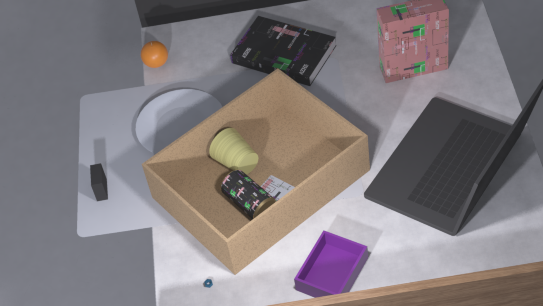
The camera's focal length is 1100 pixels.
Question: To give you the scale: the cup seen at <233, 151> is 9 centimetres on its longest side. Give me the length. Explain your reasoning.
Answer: Real size = 9.0 cm (as stated)
So the length is 9.0 cm.
